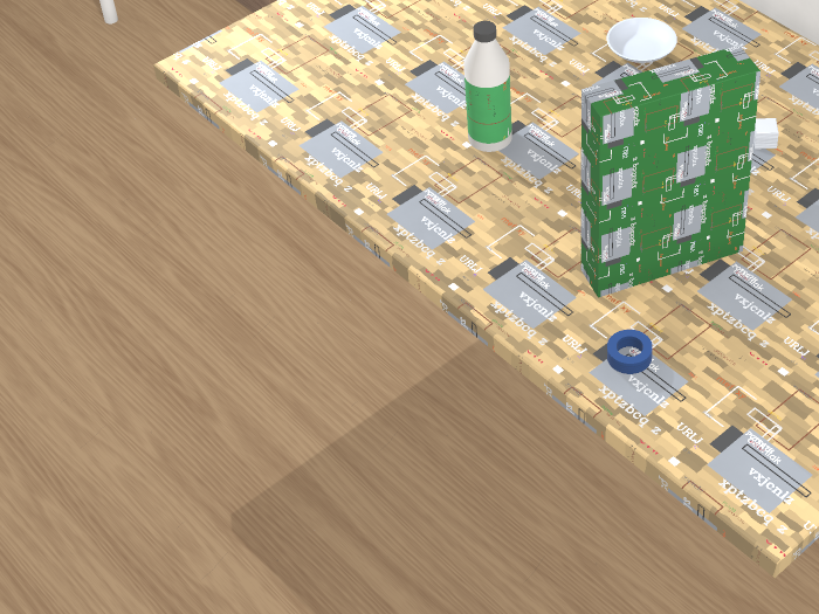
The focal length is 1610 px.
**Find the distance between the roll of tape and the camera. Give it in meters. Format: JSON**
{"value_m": 1.94}

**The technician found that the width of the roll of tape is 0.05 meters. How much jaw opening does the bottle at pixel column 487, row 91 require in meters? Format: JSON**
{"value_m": 0.05}

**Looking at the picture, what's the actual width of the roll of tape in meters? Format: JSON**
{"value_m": 0.05}

